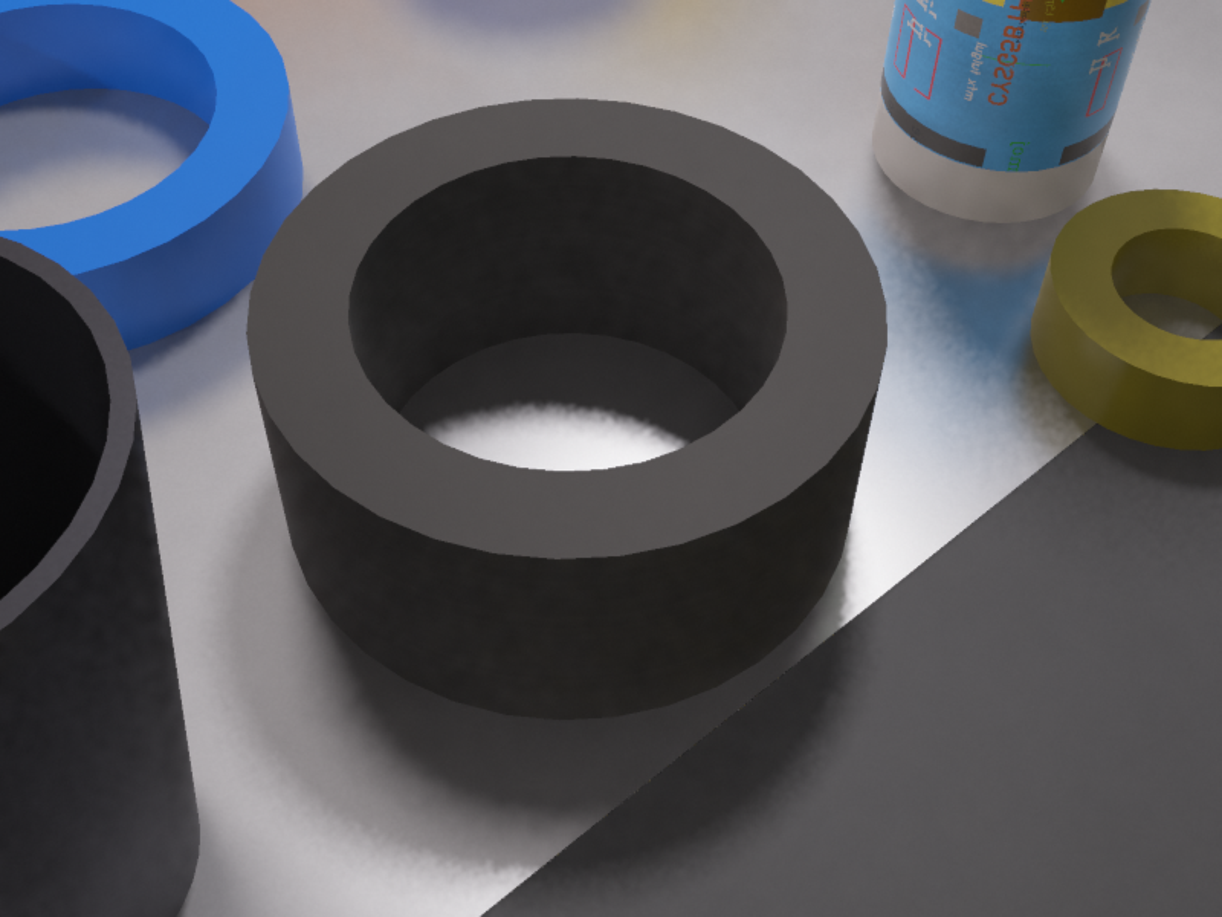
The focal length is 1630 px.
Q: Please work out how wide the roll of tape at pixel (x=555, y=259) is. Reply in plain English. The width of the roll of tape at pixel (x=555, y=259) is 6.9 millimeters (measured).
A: About 106 millimeters, going by the photo. Is 6.9 millimeters a typo?
